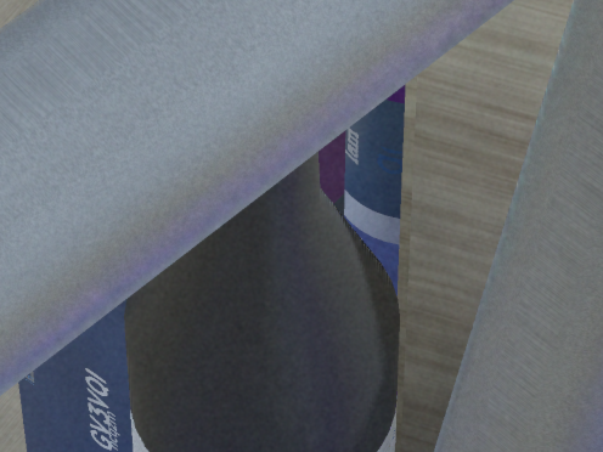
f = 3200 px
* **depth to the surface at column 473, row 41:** 84.9 cm
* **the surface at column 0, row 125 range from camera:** 50.1 cm
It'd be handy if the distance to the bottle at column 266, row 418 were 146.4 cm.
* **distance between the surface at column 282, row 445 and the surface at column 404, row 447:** 15.2 cm
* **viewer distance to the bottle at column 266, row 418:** 85.6 cm
